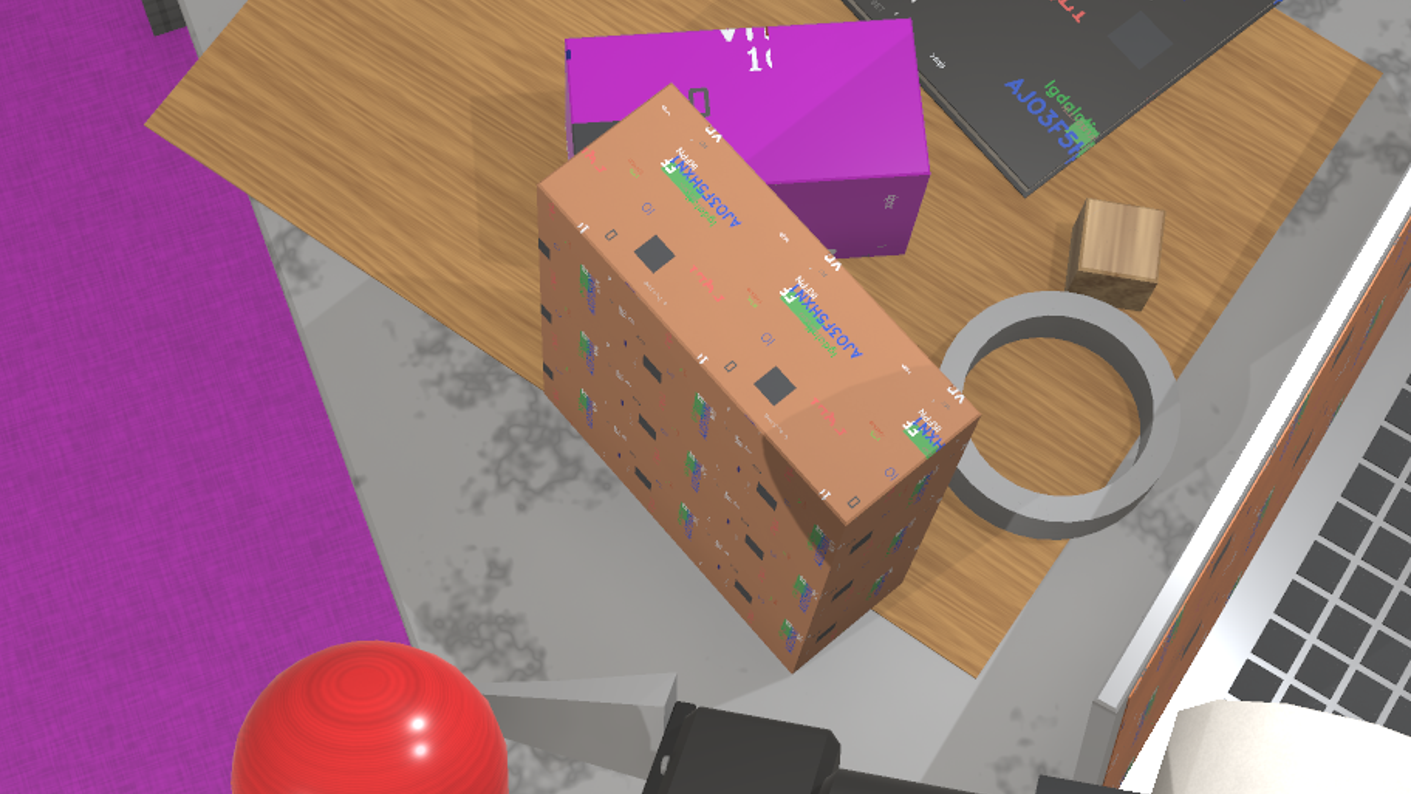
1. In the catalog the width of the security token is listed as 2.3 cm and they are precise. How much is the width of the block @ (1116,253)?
I'd put it at 3.6 cm.
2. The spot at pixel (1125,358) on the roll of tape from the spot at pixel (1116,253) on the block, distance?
The distance is about 4.2 cm.
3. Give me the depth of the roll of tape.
Approximately 97.4 cm.
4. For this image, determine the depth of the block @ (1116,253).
Maybe 97 cm.
